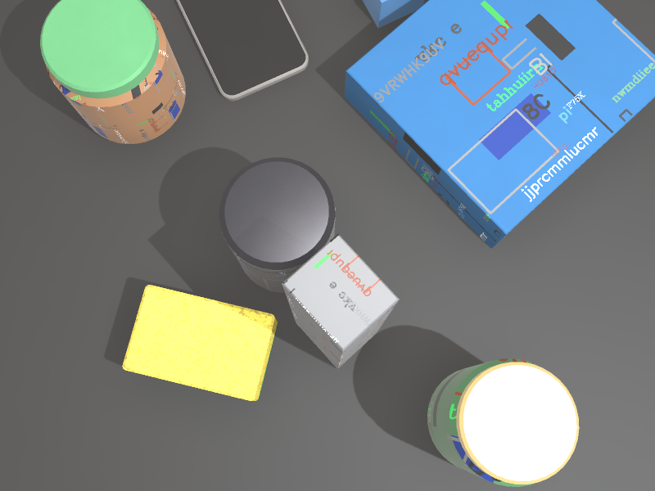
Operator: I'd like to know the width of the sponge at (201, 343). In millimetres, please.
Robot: 62 mm.
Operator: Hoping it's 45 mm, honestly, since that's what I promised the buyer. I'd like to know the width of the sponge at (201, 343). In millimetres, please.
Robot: 62 mm.
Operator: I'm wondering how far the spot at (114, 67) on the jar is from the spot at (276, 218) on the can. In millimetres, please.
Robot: 152 mm.
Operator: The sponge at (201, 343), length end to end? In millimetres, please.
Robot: 97 mm.
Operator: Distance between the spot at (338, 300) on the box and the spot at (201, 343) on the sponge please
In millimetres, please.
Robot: 180 mm.
